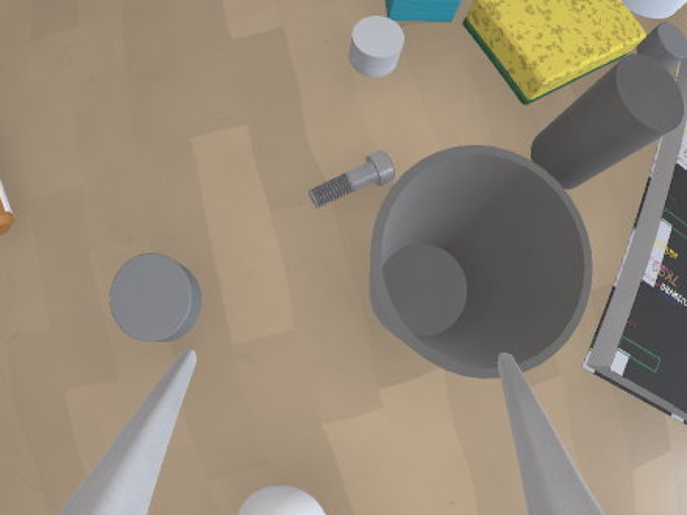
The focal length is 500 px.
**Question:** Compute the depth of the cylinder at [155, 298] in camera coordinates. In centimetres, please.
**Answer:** 20

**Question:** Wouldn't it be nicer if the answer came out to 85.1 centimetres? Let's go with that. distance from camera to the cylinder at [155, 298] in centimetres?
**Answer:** 20

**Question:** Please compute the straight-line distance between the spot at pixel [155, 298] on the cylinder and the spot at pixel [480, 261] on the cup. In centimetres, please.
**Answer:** 13.9

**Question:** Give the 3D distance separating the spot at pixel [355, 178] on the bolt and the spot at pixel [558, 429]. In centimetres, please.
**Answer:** 15.7

